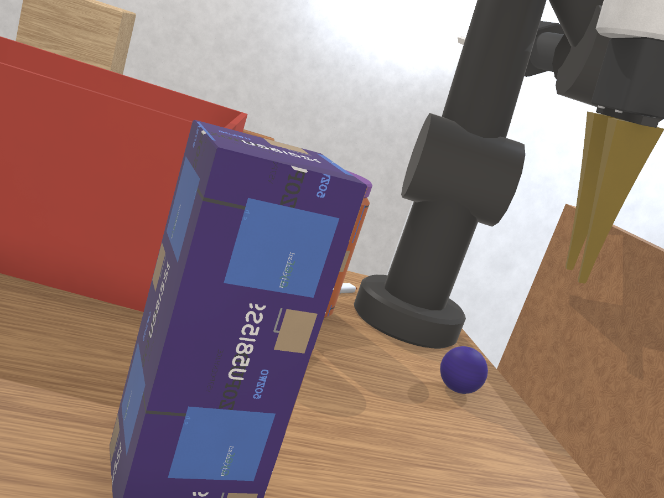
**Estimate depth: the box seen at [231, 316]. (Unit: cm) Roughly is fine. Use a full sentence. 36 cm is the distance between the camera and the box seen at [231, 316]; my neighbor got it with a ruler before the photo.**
The depth of the box seen at [231, 316] is 36 cm.

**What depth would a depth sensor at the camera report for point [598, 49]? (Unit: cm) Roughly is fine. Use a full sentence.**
Along the camera's viewing axis, point [598, 49] is 75 cm out.

